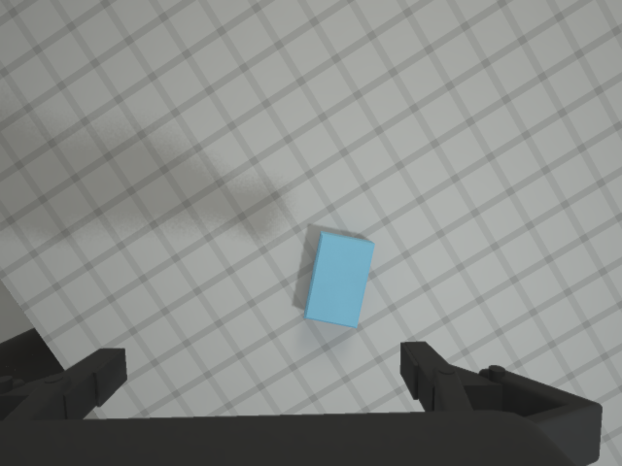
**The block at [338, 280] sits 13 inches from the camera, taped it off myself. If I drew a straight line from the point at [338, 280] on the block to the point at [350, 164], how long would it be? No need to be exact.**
4 inches

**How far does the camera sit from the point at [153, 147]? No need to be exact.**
14 inches

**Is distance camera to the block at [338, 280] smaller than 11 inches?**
No

